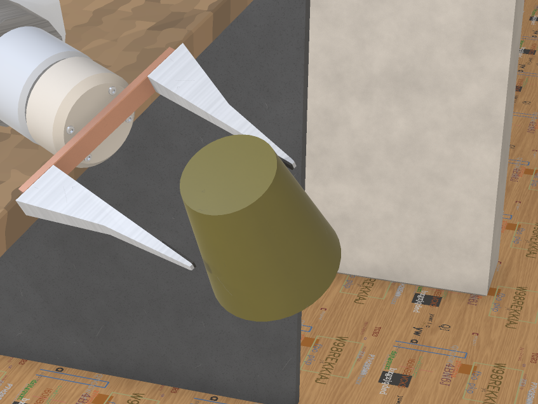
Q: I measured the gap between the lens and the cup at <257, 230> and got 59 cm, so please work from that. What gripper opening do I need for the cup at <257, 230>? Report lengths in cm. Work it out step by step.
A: Depth = 59.0 cm (as stated)
Opposite edges: (198, 246), (315, 206)
Span in pixels = √((315 - 198)² + (246 - 206)²) = 124 px
Focal length ≈ 1400 px
Actual span = depth × span in pixels / focal length = 59.0 × 124 / 1400 = 5.2 cm
